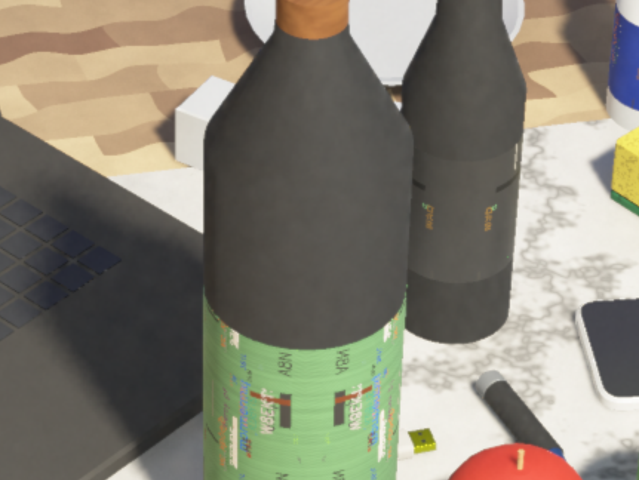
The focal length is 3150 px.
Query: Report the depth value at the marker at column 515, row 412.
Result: 1.52 m
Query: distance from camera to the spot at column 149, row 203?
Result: 1.64 m
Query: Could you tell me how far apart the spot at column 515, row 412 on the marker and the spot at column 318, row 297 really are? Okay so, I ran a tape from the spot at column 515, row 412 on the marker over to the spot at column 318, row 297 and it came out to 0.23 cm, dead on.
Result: Roughly 0.23 m. The 0.23 cm figure must have the wrong number or unit.
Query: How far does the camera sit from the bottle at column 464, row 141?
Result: 1.49 m
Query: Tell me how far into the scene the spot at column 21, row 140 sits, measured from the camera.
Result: 1.68 m
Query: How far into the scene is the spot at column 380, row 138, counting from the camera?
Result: 1.29 m
